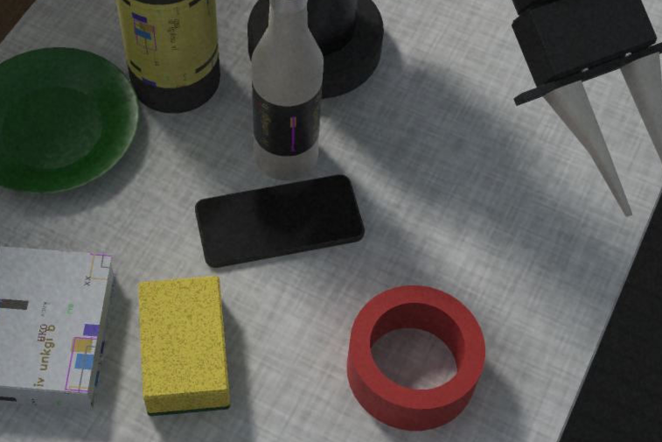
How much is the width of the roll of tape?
~4 in
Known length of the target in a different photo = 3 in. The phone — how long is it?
~6 in
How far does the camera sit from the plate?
~43 in
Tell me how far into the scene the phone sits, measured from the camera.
~40 in
